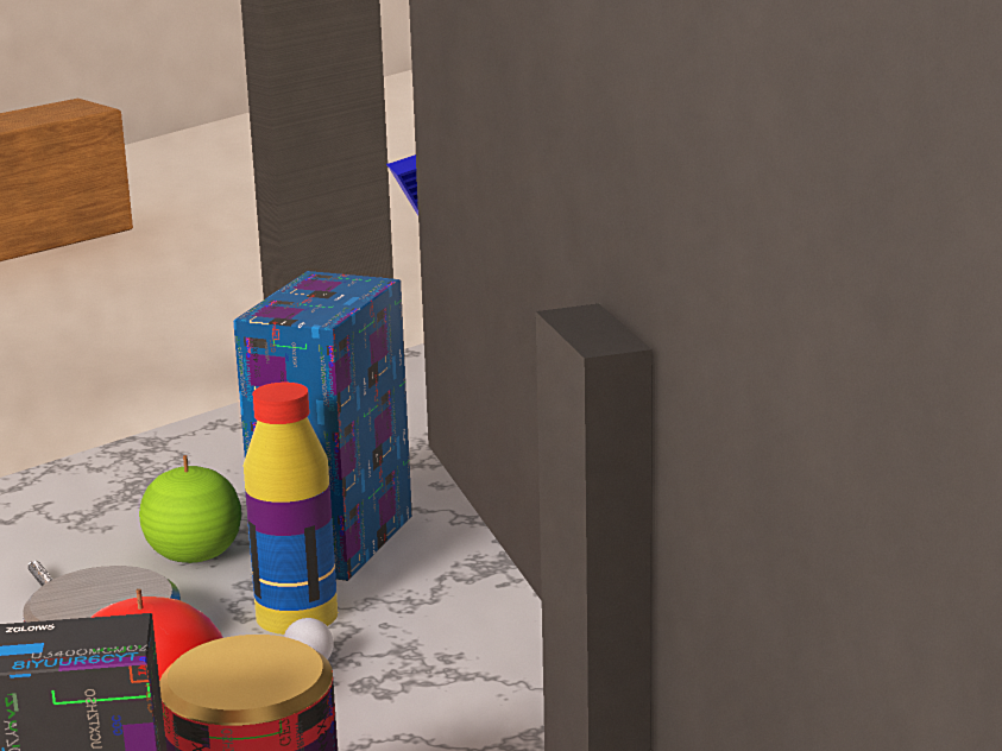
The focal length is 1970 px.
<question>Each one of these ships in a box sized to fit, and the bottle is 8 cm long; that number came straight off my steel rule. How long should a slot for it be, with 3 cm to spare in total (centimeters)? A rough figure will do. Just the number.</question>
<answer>11</answer>
